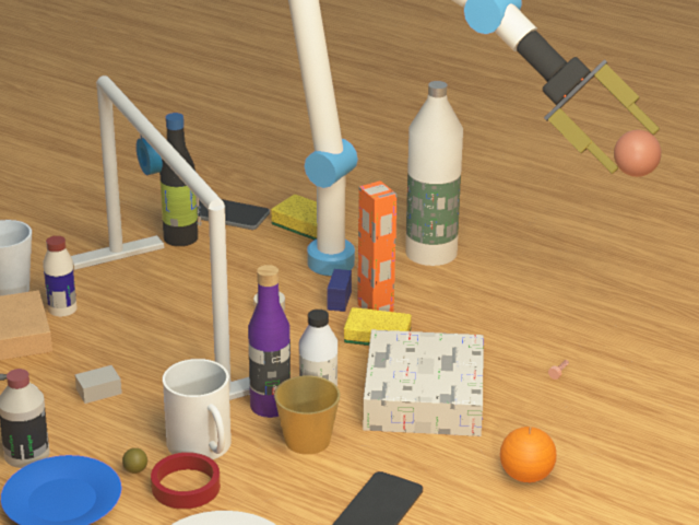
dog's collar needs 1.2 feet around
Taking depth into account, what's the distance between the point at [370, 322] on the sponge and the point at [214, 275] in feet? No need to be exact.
1
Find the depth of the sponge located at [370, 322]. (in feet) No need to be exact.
8
